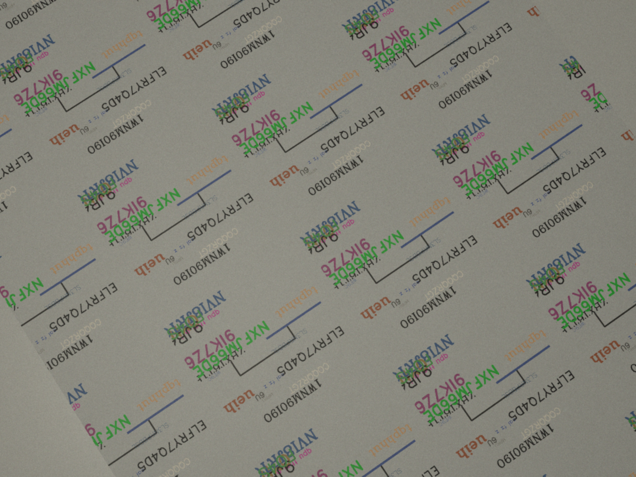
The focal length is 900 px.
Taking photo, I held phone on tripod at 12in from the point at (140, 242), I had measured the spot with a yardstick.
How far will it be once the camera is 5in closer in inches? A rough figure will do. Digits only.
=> 7
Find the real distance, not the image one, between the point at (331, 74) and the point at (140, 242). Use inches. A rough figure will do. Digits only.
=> 3
